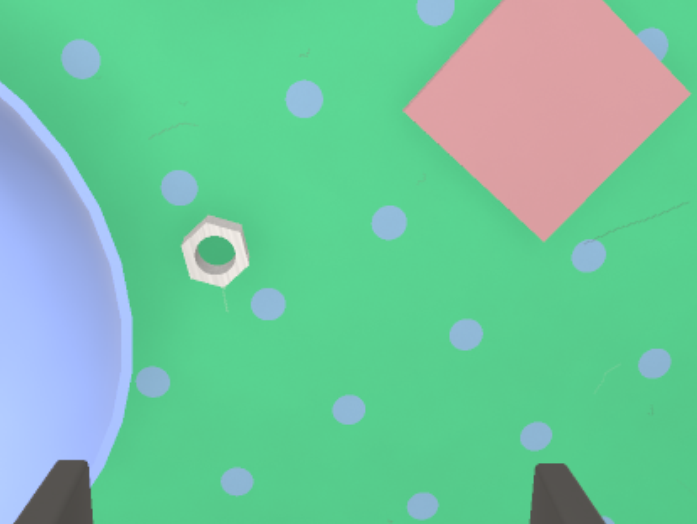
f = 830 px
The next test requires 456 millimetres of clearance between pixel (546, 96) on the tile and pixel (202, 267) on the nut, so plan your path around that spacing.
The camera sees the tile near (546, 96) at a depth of 264 millimetres.
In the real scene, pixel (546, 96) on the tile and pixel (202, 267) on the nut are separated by 121 millimetres, point to point.
